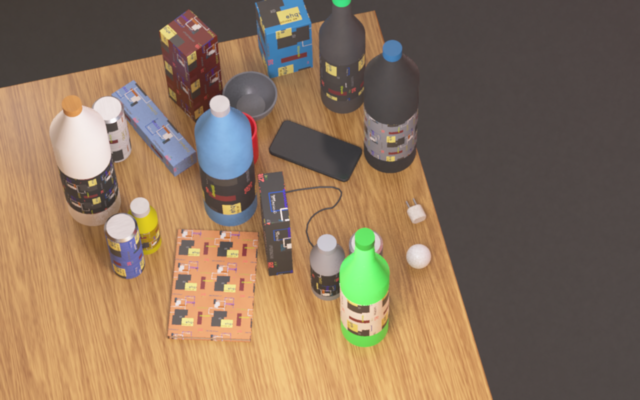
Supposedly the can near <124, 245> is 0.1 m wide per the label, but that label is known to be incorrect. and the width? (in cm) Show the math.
Distance from the camera ≈ 328.4 cm
Opposite edges: (108, 249), (140, 242)
Size in the image = √((140 - 108)² + (249 - 242)²) = 33 px
Focal length ≈ 2080 px
True size = distance from the camera × size in the image / focal length = 328.4 × 33 / 2080 = 5.2 cm
